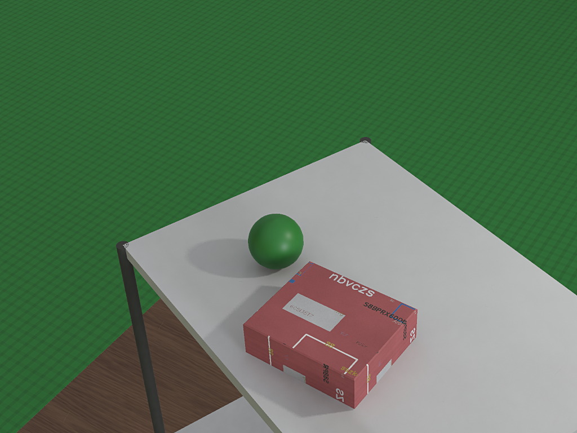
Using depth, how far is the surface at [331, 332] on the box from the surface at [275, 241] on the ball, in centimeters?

9.1 cm

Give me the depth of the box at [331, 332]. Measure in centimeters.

60.9 cm

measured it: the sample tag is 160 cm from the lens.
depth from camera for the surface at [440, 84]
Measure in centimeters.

322.3 cm

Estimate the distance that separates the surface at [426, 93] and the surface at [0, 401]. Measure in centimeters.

168.6 cm

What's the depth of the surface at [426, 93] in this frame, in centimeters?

318.3 cm

